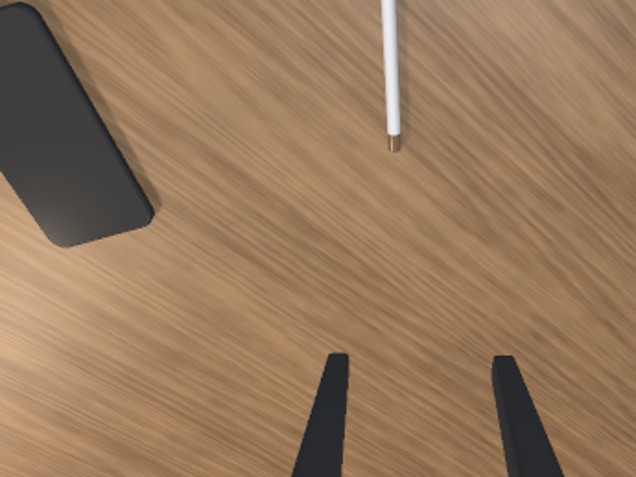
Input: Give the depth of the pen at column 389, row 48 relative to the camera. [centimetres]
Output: approximately 35.3 cm
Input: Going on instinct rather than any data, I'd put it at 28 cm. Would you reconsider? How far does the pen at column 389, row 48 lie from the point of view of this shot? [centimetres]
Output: approximately 35.3 cm
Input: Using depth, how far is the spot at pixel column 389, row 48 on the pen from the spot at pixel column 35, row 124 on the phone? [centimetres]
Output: approximately 22.6 cm
